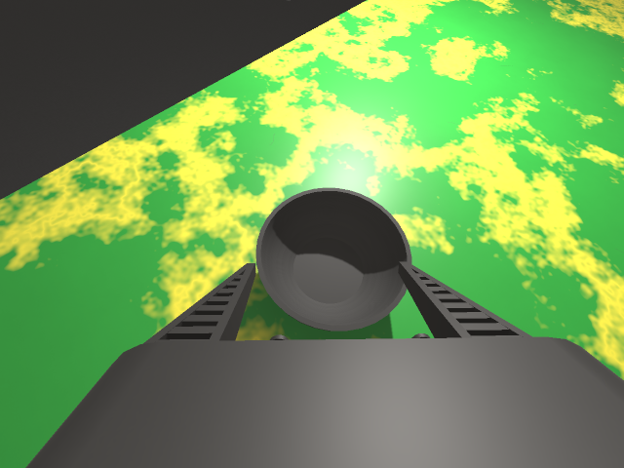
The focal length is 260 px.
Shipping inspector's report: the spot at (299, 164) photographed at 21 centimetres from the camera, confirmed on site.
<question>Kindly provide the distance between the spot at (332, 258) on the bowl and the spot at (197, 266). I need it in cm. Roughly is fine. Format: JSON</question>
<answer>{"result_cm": 8}</answer>
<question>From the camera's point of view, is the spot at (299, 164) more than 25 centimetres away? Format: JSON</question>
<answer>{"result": false}</answer>
